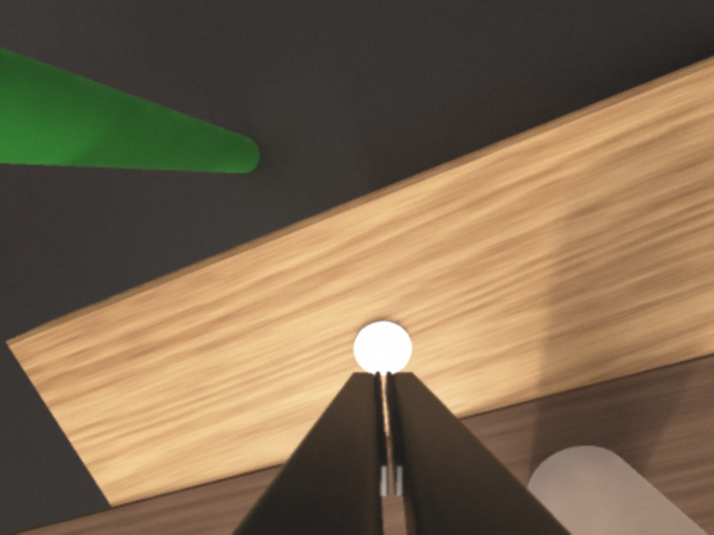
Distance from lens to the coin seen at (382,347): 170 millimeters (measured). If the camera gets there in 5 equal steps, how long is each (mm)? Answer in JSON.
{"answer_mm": 34}
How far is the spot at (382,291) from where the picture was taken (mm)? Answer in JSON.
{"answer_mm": 166}
